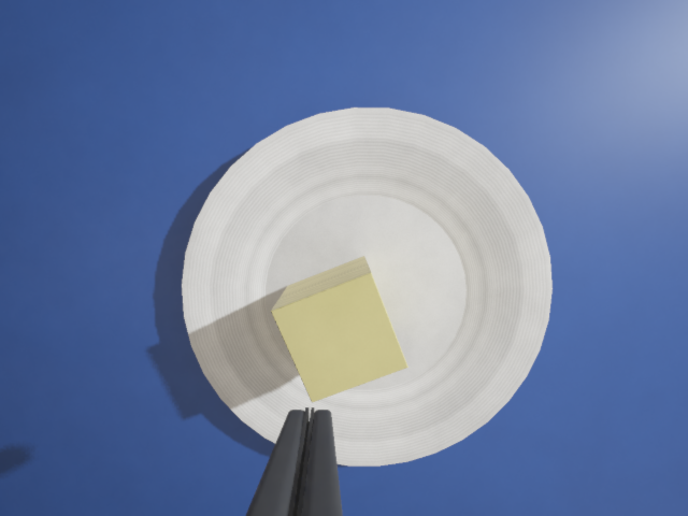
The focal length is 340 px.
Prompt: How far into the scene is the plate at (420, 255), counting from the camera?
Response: about 9 inches

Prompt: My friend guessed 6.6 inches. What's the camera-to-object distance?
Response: about 9 inches

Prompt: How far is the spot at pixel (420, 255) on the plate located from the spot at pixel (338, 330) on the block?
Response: about 3.4 inches

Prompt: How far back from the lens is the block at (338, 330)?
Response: about 7 inches

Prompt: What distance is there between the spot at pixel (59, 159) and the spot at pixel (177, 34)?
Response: about 4.5 inches

